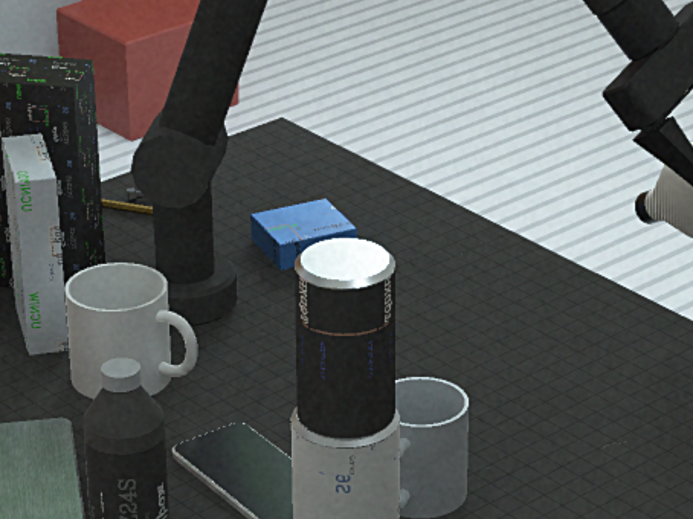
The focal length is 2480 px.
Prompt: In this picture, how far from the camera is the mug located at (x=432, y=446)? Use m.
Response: 1.93 m

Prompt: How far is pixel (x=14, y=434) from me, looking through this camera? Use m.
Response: 2.05 m

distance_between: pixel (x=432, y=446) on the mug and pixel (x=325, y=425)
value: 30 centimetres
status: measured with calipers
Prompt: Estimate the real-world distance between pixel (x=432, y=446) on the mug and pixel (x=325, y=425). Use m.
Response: 0.3 m

